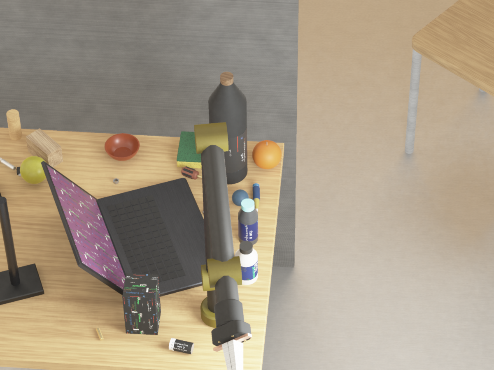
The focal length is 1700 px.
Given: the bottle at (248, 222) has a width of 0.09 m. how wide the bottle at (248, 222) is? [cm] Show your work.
Physical size ~ 9.0 cm, as given
No estimate is needed, so the answer is 9.0 cm.
